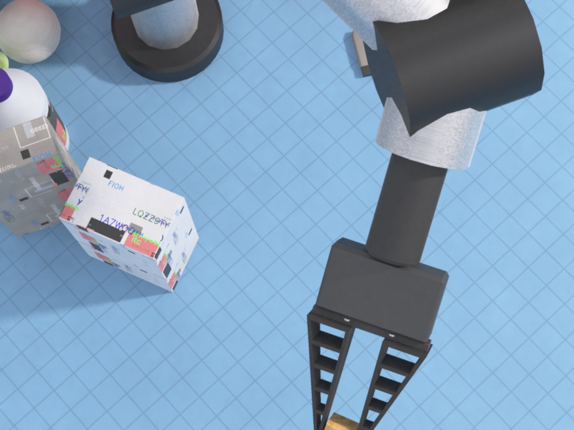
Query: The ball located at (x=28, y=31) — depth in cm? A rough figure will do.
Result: 115
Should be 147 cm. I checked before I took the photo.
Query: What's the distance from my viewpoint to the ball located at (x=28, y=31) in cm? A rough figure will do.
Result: 147
